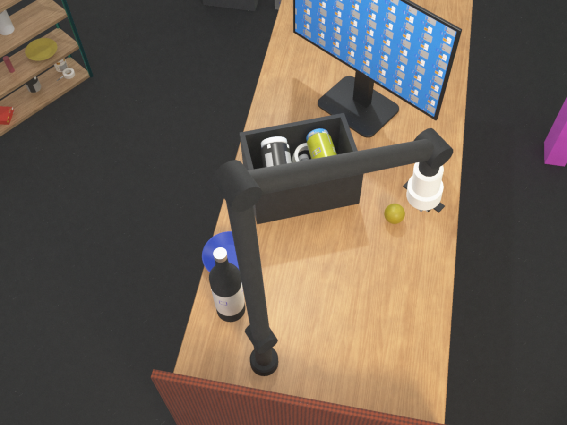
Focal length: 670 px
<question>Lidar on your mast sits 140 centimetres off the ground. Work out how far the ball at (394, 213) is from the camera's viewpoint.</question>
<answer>184.5 centimetres</answer>
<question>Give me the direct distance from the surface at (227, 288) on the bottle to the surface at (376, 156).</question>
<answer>57.8 centimetres</answer>
